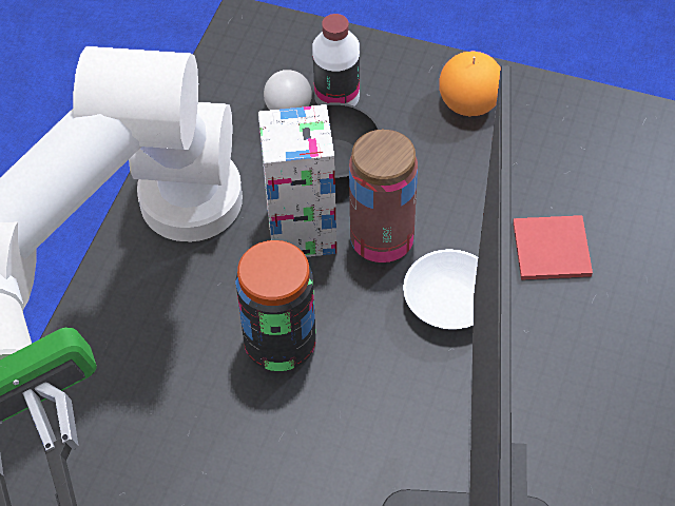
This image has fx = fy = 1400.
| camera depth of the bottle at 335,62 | 1.6 m. |
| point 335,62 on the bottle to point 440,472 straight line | 0.49 m. |
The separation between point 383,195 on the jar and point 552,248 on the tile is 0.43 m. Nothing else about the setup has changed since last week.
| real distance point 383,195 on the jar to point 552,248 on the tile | 0.43 m. |
